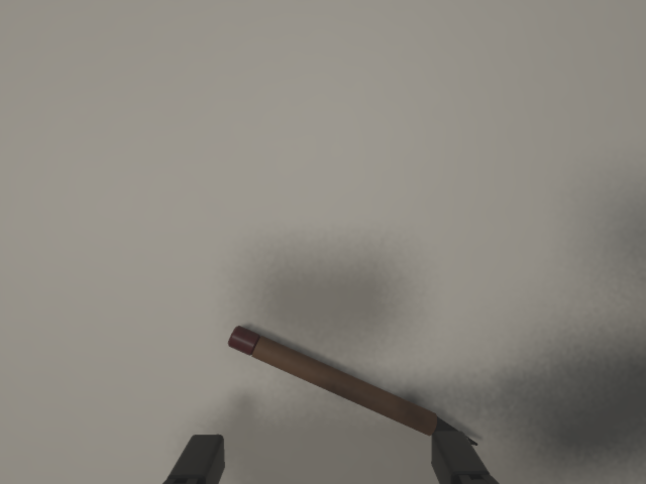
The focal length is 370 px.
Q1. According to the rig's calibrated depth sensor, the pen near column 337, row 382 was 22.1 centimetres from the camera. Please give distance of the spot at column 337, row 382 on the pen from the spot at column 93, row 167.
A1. 19.9 centimetres

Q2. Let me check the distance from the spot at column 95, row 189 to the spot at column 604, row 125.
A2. 30.8 centimetres

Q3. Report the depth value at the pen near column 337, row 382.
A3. 22.1 centimetres

